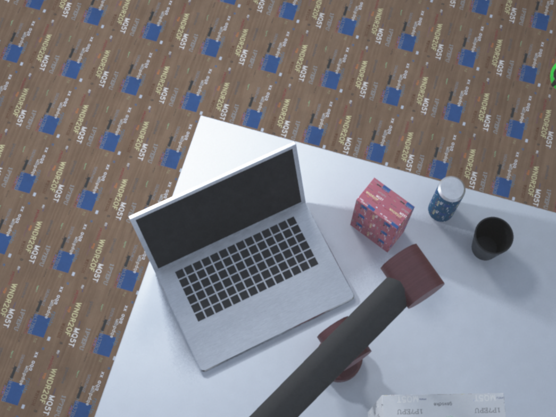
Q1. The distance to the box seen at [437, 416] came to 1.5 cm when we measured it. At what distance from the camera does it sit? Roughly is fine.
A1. About 1.5 m, going by the photo. Is 1.5 cm a typo?

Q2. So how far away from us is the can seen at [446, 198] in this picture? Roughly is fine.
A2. 1.8 m

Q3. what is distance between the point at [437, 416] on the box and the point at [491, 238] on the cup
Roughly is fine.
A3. 0.5 m

